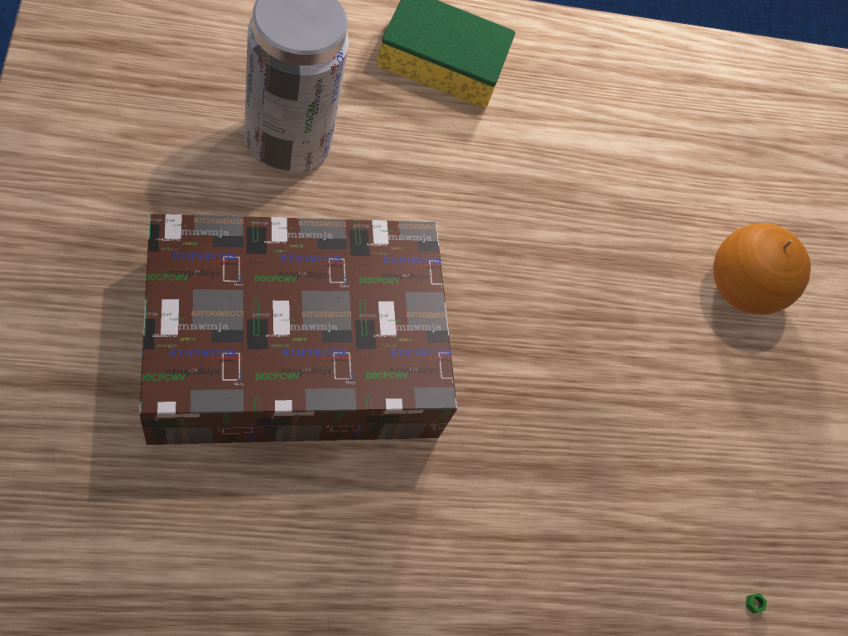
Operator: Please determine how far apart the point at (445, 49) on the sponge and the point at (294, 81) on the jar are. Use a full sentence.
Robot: The 3D distance between the point at (445, 49) on the sponge and the point at (294, 81) on the jar comes to 207 mm.
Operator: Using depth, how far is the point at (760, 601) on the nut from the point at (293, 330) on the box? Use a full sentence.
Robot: The 3D distance between the point at (760, 601) on the nut and the point at (293, 330) on the box comes to 404 mm.
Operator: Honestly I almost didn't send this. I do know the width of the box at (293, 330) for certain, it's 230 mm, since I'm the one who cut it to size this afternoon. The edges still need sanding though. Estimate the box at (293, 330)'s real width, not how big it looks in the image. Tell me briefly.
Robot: The width of the box at (293, 330) is 230 mm.
